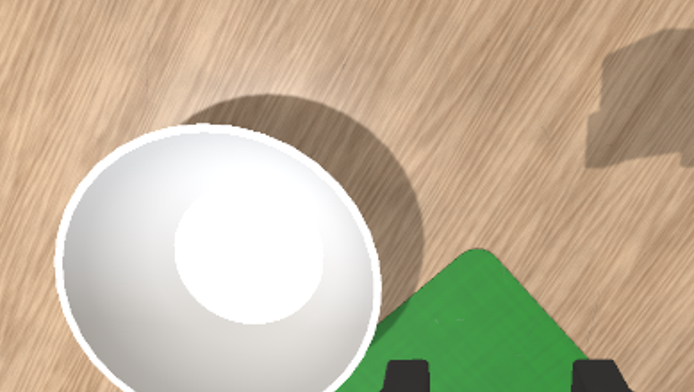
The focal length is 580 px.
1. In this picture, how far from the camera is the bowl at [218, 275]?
~27.9 cm
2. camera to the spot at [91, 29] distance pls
~26.7 cm
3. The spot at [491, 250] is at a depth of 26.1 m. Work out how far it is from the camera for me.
That 26.1 m doesn't fit this picture. I'd estimate 26.1 cm.
